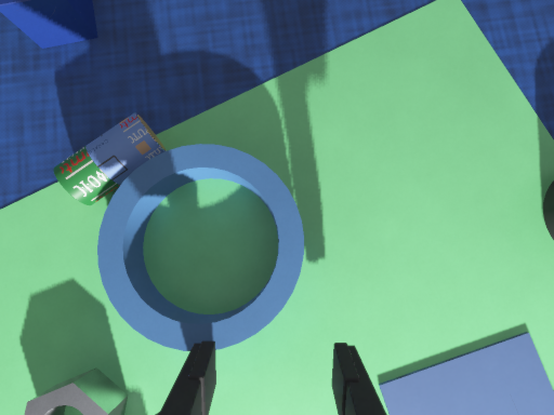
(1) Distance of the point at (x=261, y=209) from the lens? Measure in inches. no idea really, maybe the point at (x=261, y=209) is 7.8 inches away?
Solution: 7.2 inches
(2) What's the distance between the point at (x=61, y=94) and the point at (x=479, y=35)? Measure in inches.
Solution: 10.2 inches
